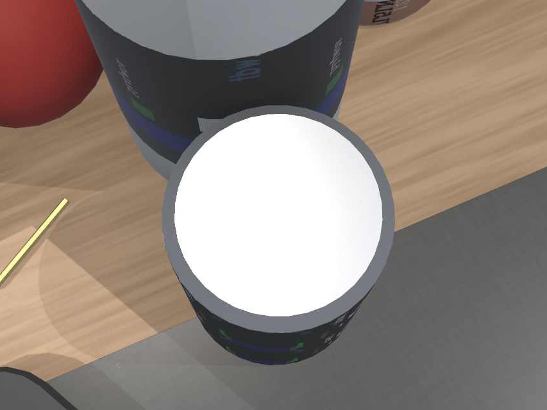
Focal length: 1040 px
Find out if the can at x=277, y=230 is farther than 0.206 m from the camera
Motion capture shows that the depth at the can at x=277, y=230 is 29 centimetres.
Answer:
Yes
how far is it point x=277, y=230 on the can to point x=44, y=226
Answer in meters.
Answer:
0.153
